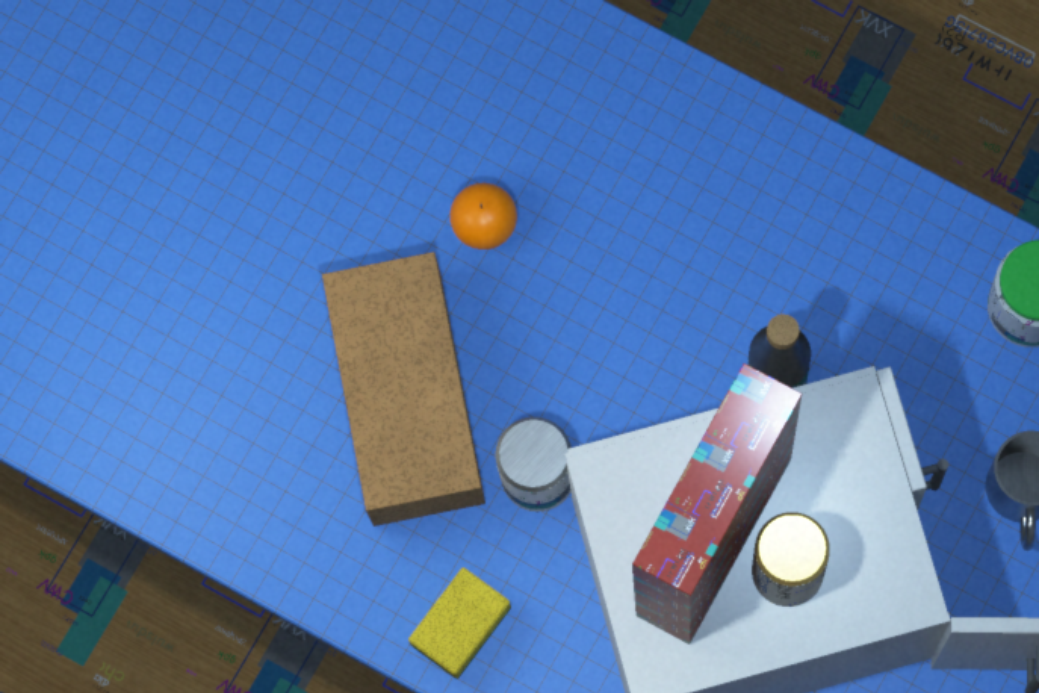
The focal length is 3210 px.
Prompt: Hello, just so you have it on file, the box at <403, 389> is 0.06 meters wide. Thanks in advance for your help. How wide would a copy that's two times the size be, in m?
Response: 0.12 meters

